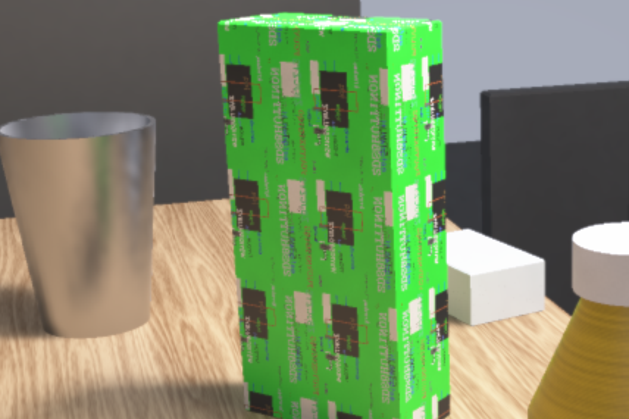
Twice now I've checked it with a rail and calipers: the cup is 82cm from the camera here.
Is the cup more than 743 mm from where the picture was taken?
Yep
